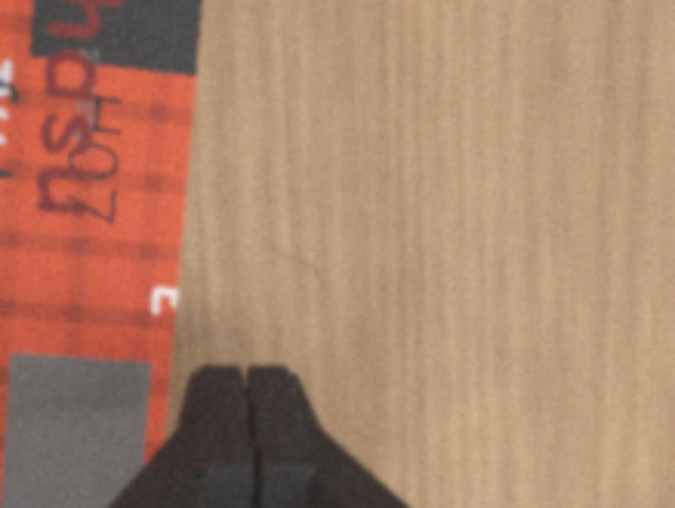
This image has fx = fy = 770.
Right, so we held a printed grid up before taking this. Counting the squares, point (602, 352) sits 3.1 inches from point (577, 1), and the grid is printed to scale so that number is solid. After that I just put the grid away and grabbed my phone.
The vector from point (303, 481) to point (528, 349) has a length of 3.9 inches.
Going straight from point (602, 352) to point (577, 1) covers 3.1 inches.
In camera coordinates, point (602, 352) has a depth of 7.6 inches.
